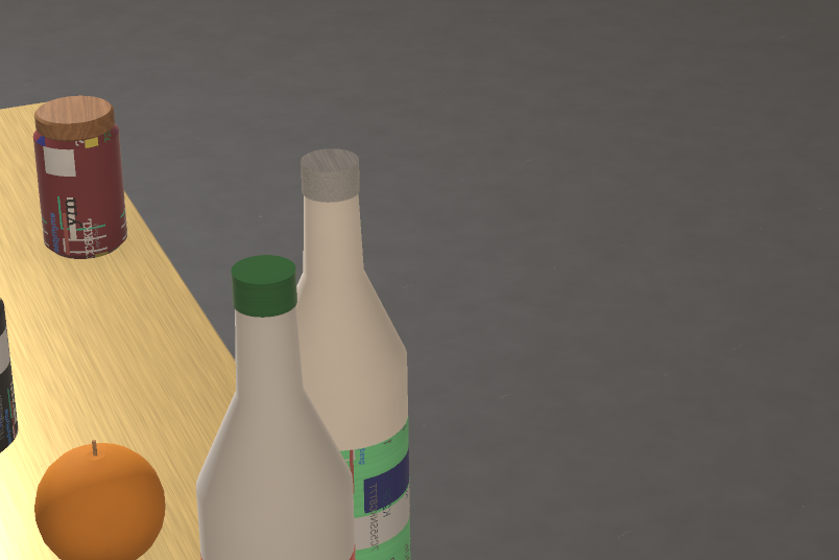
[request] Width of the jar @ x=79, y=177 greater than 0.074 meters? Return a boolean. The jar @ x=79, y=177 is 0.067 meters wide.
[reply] false
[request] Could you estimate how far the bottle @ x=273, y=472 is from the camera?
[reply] 0.956 meters.
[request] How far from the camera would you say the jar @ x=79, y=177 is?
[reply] 1.612 meters.
